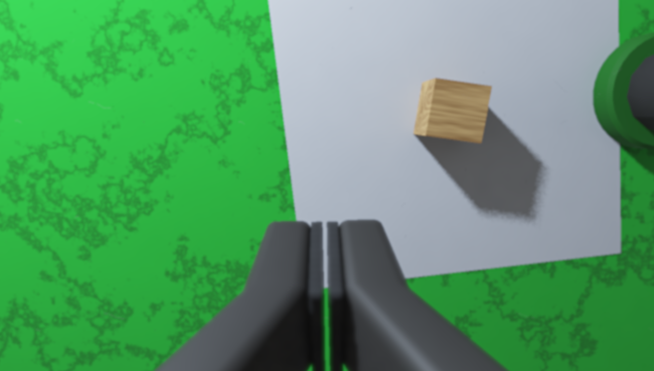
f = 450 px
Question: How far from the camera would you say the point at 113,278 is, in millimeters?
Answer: 373 mm

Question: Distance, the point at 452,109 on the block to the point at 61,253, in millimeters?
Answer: 332 mm

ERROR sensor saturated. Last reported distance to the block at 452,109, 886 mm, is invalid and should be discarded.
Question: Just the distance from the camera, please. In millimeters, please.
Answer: 320 mm

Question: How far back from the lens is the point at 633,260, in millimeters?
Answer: 384 mm

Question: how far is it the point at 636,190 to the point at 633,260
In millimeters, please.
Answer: 60 mm

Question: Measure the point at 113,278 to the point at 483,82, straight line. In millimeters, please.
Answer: 343 mm

